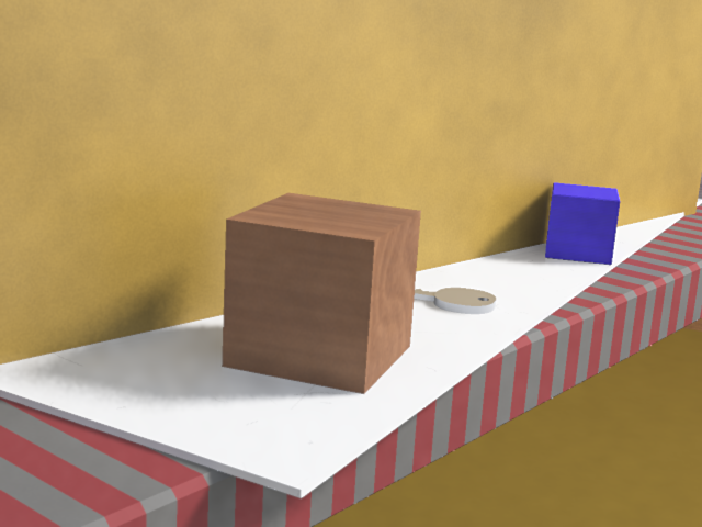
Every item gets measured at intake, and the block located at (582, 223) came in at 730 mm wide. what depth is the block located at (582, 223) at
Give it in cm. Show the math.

730 mm can't be right, so I'll go by the picture.
Real size ≈ 2.7 cm
Opposite edges: (548, 219), (617, 227)
Apparent size = √((617 − 548)² + (227 − 219)²) = 69 px
Focal length ≈ 1040 px
Distance = focal length × real size ÷ apparent size = 1040 × 2.7 ÷ 69 = 40.7 cm
